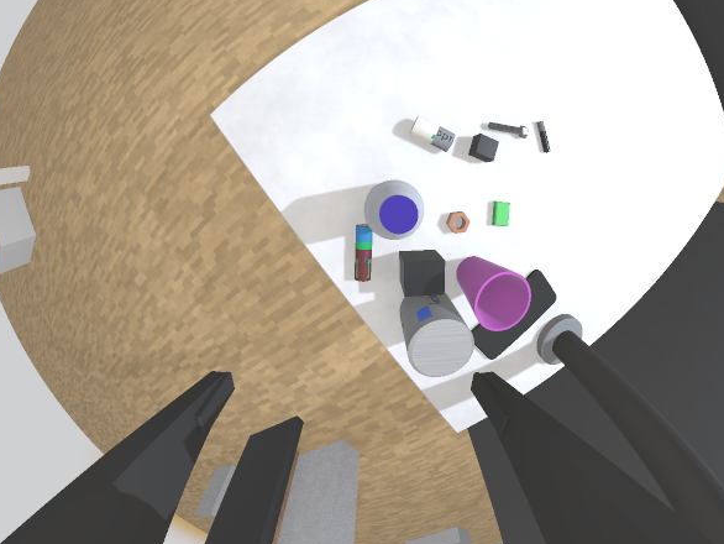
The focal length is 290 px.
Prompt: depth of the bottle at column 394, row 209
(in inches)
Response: Approximately 8.4 inches.

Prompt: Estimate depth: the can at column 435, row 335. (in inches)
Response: Approximately 11 inches.

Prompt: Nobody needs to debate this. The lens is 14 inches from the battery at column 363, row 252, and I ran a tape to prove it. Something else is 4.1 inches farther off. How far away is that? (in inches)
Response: 18.1 inches.

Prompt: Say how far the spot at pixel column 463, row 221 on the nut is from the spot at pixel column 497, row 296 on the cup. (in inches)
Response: Approximately 4.2 inches.

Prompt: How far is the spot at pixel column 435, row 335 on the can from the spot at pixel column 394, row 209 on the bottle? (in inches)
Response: Approximately 5.6 inches.

